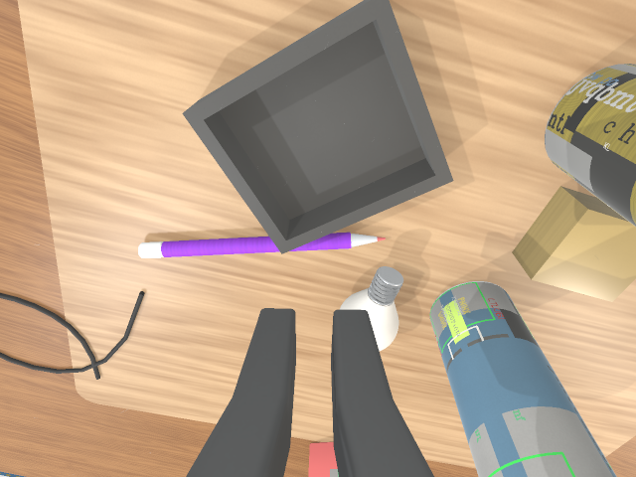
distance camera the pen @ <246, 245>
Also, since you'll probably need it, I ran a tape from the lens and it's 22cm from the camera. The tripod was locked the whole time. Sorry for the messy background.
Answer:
22cm
